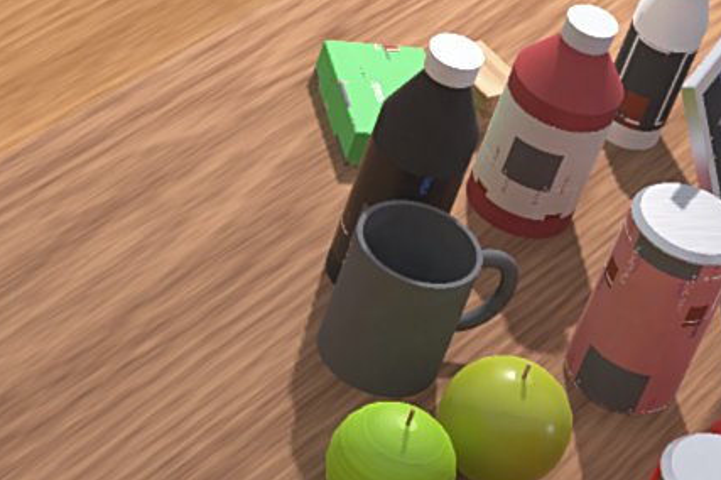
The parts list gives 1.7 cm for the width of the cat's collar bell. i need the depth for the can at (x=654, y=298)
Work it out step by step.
Physical size ≈ 13.3 cm
Opposite edges: (602, 407), (704, 191)
Apparent size = √((704 − 602)² + (407 − 191)²) = 239 px
Focal length ≈ 2890 px
Distance = focal length × physical size ÷ apparent size = 2890 × 13.3 ÷ 239 = 160.8 cm
